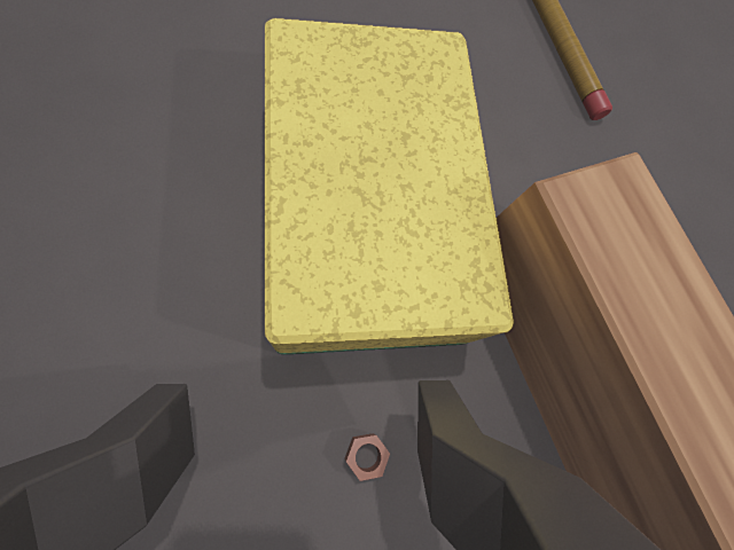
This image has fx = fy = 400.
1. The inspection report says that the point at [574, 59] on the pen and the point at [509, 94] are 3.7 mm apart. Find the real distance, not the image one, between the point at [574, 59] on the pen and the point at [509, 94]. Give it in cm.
It looks closer to 3.7 centimetres, so I'd double-check that 3.7 mm.
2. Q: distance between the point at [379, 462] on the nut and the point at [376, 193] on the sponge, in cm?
around 8.9 centimetres
